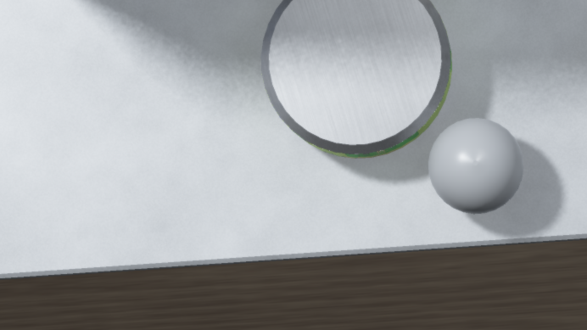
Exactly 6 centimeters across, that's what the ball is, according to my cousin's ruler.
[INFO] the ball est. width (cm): 6
